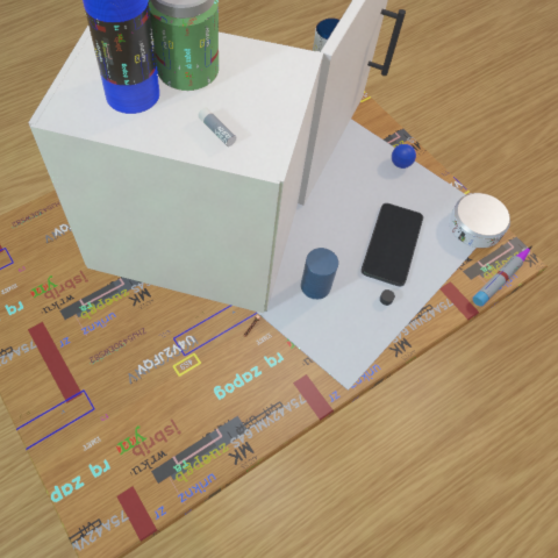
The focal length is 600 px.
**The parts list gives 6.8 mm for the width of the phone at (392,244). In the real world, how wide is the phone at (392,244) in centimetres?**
6.8 mm can't be right. It looks like about 6.8 centimetres.

